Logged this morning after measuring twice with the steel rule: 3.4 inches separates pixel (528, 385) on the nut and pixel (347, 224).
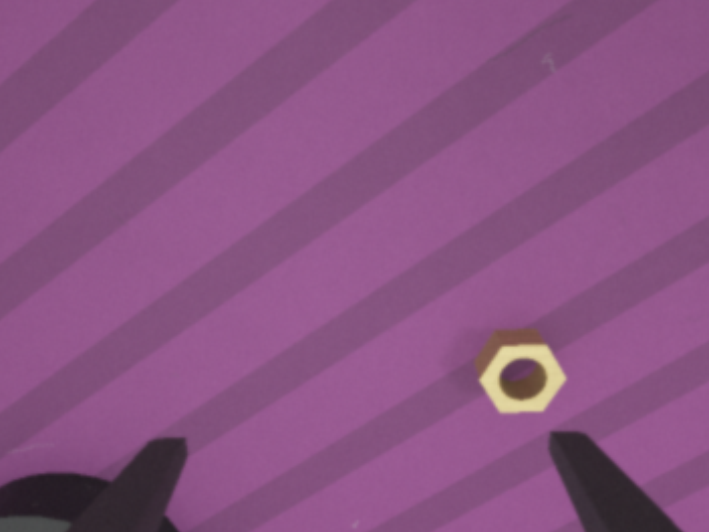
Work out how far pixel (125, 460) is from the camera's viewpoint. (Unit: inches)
9 inches
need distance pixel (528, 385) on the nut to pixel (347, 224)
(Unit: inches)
3.4 inches
